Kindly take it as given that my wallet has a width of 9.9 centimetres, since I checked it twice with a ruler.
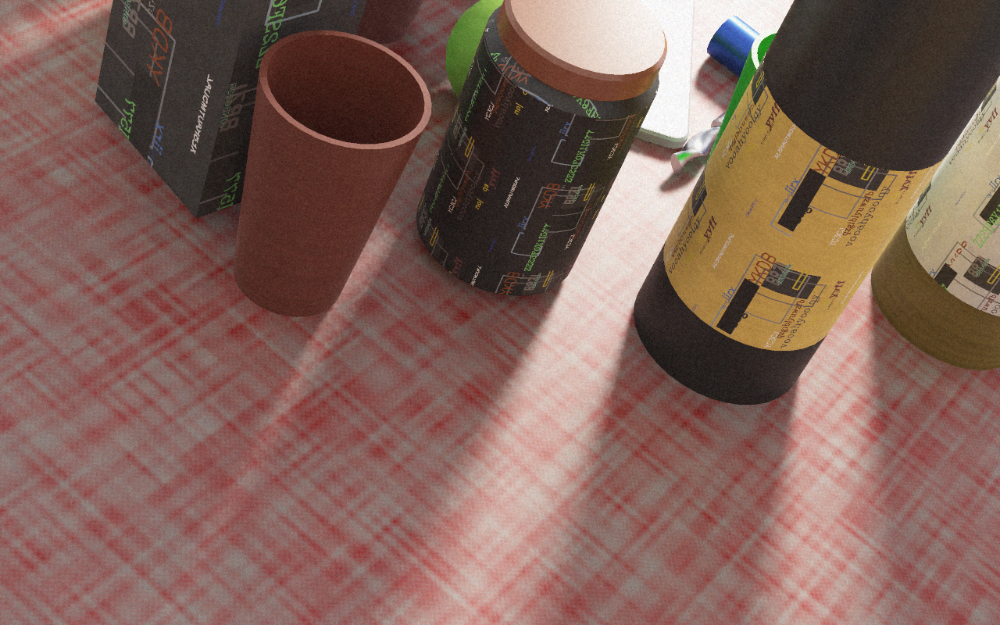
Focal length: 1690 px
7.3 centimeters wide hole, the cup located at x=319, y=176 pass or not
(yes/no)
Yes.

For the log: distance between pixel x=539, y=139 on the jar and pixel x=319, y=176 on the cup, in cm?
About 10.3 centimeters.

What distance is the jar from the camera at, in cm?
72.6 centimeters.

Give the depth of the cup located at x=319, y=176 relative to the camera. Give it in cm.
It's roughly 68 centimeters from the lens.

